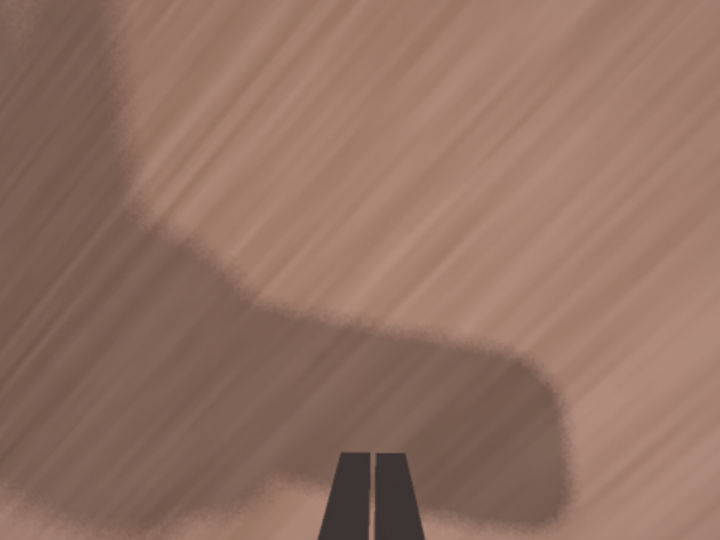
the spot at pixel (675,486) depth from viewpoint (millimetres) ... 120
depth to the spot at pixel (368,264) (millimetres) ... 140
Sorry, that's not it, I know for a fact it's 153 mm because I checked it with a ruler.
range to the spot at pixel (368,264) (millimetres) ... 153
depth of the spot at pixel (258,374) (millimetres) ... 162
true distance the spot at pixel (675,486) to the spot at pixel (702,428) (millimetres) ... 13
